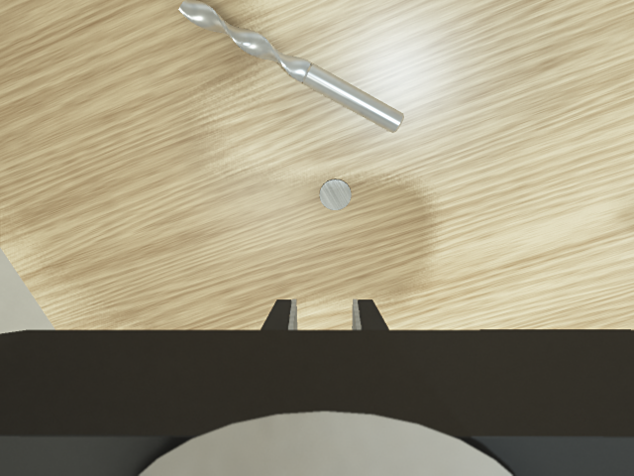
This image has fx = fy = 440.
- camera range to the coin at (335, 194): 26 centimeters
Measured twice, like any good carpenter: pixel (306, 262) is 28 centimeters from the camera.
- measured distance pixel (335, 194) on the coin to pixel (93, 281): 17 centimeters
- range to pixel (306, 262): 28 centimeters
